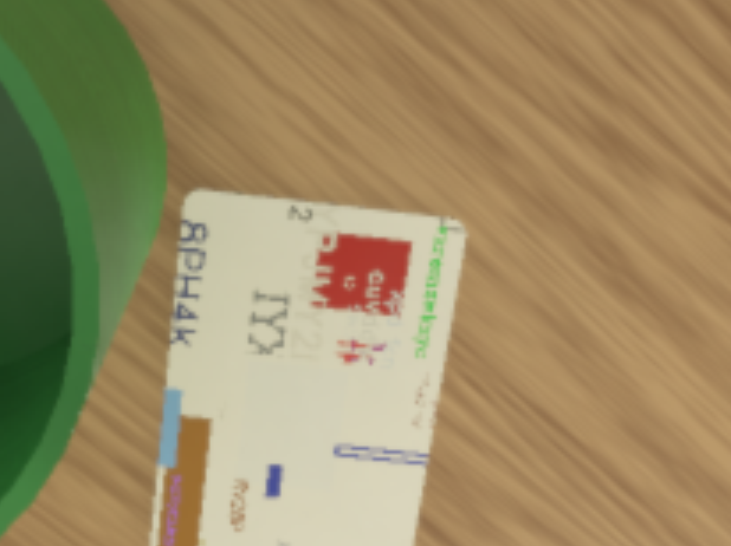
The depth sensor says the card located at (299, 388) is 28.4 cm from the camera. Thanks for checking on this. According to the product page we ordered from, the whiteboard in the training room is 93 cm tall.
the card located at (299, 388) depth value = 28.4 cm.
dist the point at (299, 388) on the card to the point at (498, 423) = 5.4 cm.
